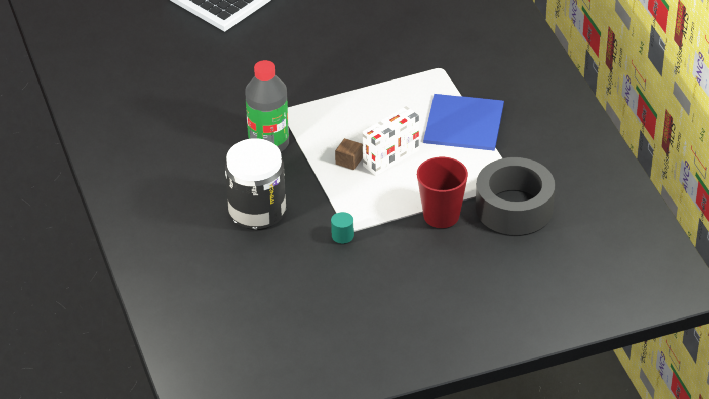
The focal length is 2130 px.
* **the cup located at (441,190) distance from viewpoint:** 307 cm.
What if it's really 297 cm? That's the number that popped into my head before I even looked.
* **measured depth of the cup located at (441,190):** 307 cm.
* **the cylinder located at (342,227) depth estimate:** 301 cm.
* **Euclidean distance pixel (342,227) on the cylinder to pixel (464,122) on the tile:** 31 cm.
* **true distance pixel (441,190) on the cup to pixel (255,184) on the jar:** 28 cm.
